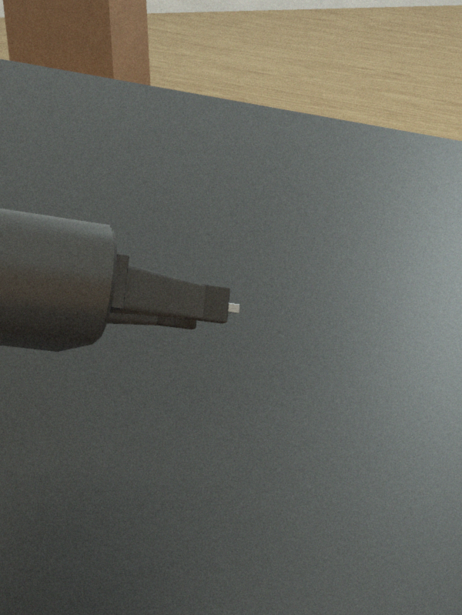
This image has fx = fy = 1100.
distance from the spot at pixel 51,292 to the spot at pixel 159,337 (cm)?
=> 25 centimeters.
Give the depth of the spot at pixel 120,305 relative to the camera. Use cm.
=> 48 centimeters.
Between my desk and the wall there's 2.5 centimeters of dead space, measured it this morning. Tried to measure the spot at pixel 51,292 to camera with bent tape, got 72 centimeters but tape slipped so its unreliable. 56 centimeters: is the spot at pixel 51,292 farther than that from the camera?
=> No.
